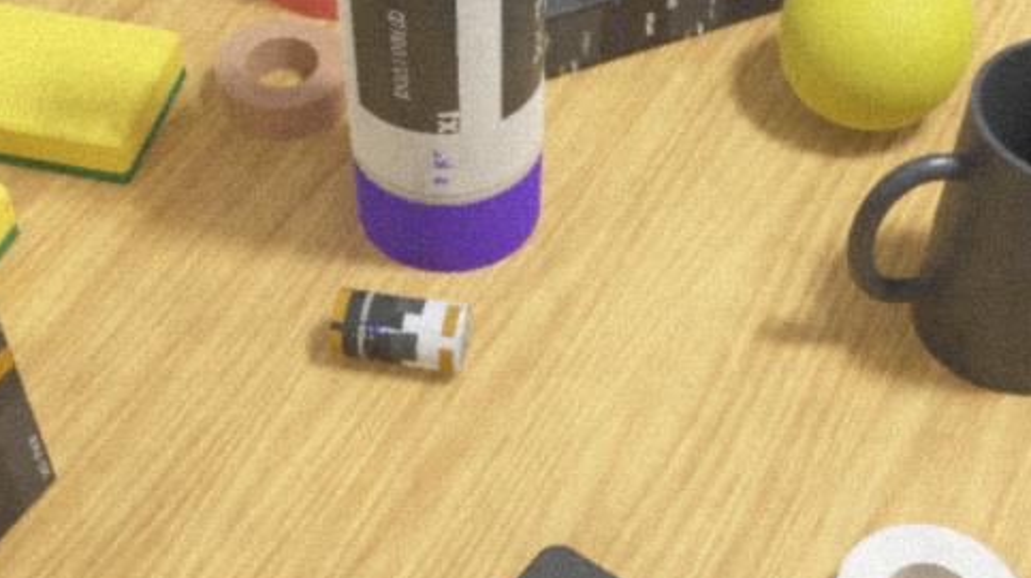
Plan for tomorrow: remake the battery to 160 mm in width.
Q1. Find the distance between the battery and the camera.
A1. 635 mm

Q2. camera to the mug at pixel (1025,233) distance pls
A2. 580 mm

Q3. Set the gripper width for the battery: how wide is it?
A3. 24 mm

